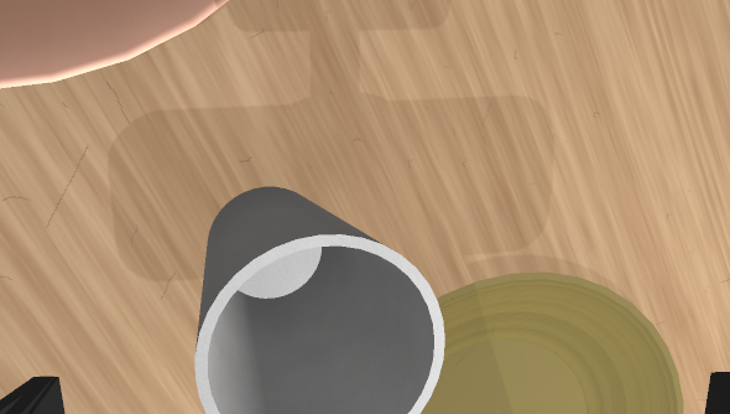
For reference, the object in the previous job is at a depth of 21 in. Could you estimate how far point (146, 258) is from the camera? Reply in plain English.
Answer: The range from the camera to point (146, 258) is 11.4 in.
